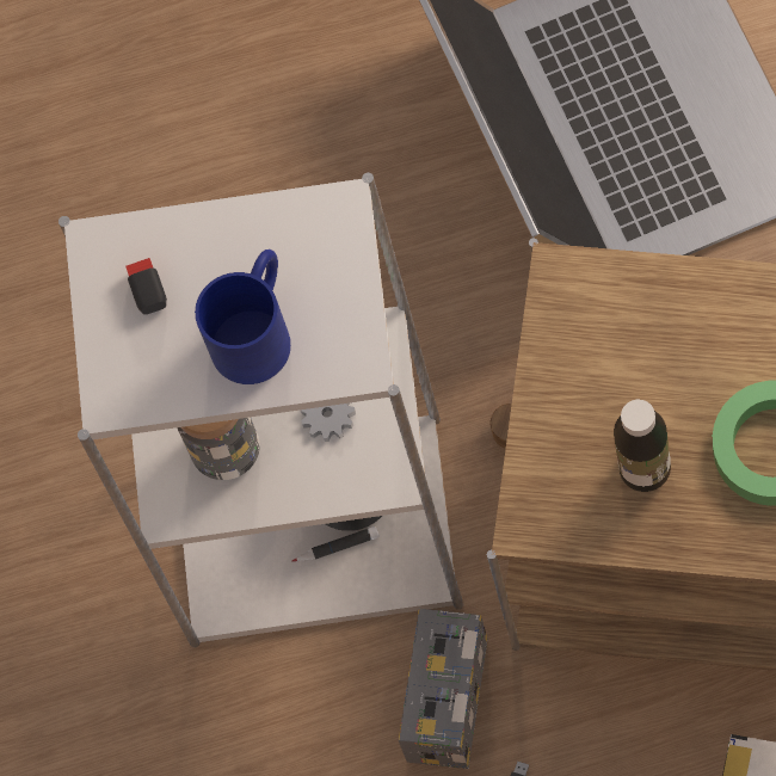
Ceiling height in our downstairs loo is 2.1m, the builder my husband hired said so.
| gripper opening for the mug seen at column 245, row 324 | 0.07m |
